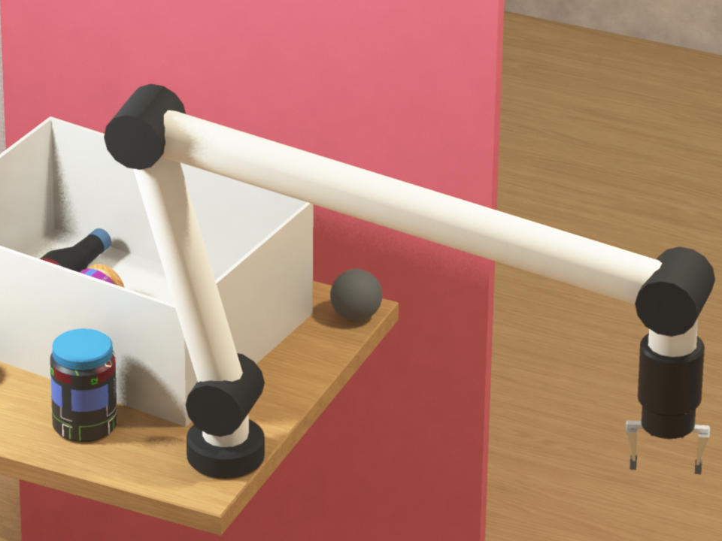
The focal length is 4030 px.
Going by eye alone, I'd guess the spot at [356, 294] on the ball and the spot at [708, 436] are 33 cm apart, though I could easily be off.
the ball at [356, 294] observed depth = 510 cm
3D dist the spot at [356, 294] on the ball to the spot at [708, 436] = 64 cm
